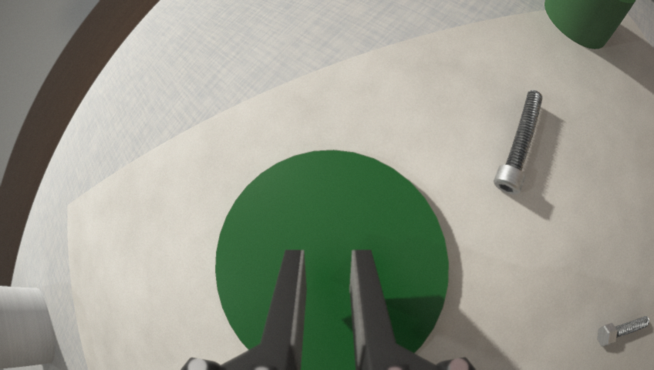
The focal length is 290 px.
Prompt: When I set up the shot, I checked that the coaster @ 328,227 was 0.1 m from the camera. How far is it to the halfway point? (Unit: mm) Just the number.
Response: 50

